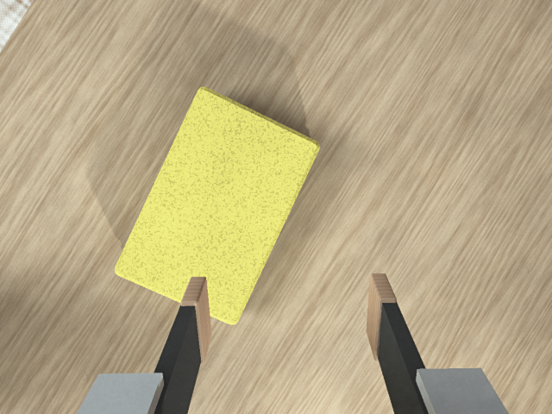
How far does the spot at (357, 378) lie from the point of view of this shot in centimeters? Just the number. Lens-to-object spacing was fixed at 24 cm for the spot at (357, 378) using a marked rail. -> 24
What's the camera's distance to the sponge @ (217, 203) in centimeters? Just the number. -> 20.6
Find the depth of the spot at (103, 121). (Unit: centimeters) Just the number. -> 22.6
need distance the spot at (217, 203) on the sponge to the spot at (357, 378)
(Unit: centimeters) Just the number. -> 12.9
